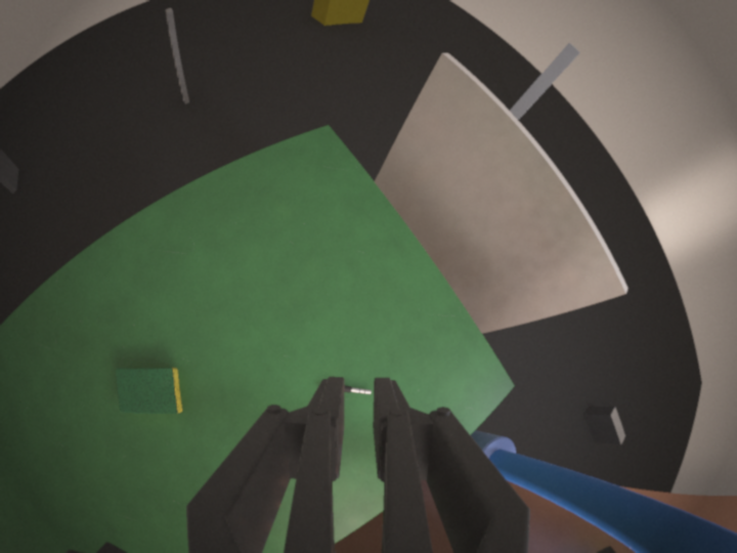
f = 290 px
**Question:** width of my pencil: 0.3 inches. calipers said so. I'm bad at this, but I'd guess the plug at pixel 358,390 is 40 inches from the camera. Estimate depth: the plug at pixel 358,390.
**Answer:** approx. 15.4 inches

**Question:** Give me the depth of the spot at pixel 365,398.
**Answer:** approx. 15.7 inches

